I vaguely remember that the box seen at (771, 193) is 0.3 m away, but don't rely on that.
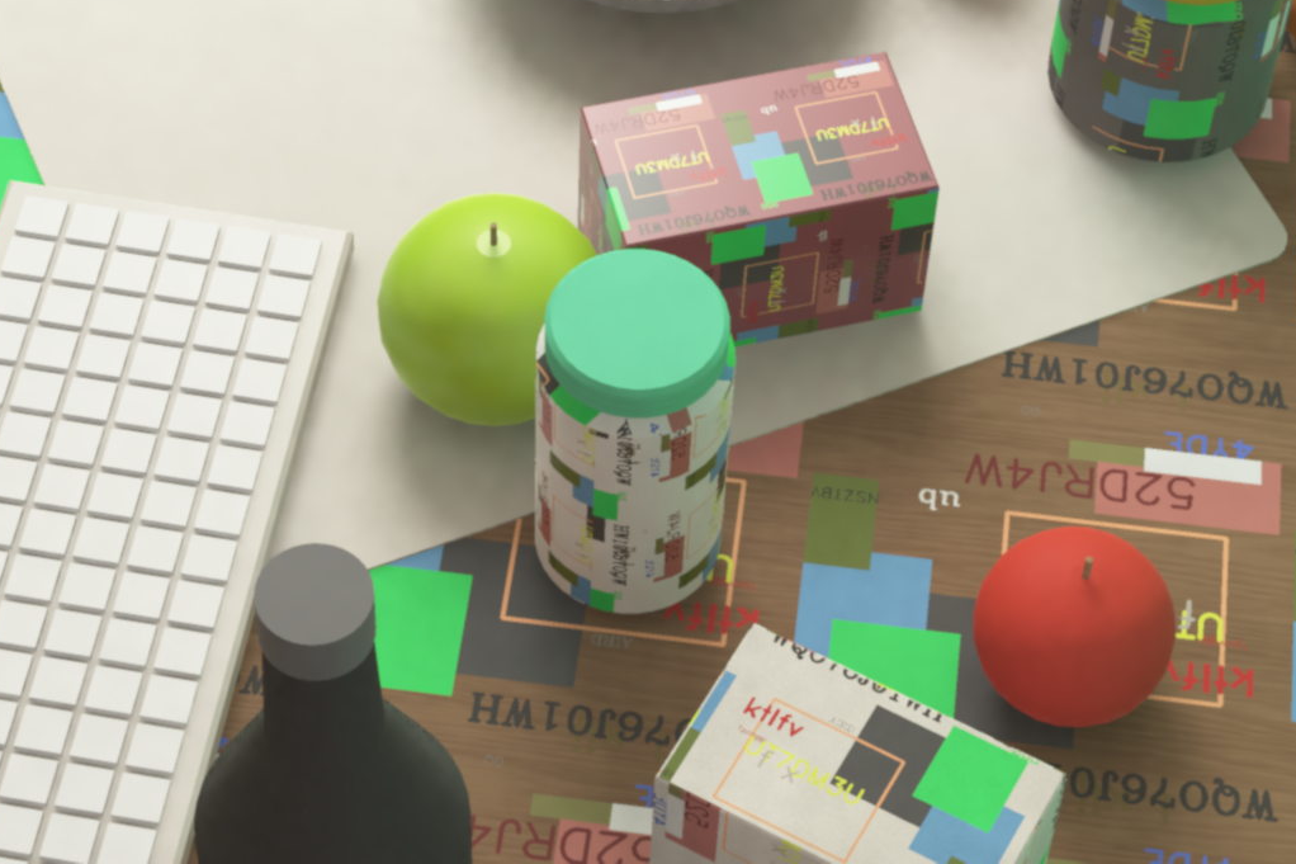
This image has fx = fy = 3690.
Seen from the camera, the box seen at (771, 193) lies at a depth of 1.28 m.
